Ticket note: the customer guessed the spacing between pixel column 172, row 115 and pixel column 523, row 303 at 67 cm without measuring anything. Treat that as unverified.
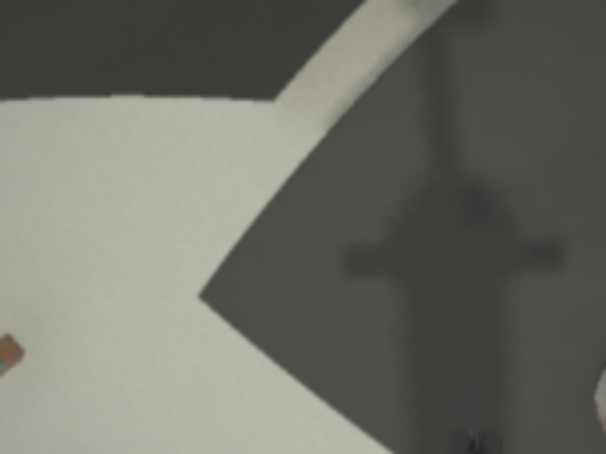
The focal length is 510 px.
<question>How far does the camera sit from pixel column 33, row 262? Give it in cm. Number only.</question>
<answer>134.1</answer>
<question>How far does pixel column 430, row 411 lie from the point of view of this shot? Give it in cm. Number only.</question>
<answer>31.5</answer>
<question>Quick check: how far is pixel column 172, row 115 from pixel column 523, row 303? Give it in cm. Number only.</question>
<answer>101.8</answer>
